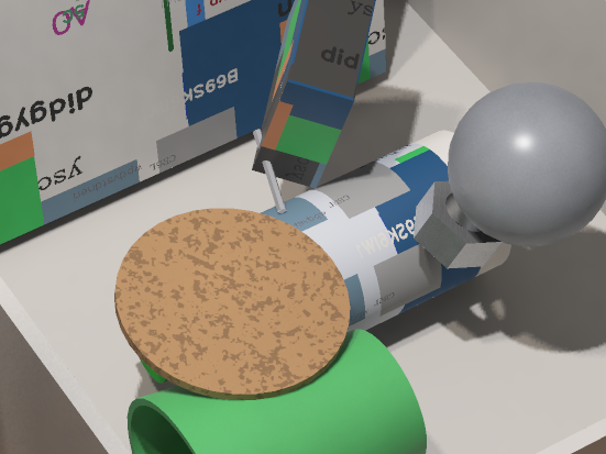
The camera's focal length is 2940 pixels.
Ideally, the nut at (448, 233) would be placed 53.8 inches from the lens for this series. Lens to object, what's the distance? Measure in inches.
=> 47
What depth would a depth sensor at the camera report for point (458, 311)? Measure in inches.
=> 49.8
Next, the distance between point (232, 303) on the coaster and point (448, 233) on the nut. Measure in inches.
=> 3.9
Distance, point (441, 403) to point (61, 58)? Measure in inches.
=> 8.5
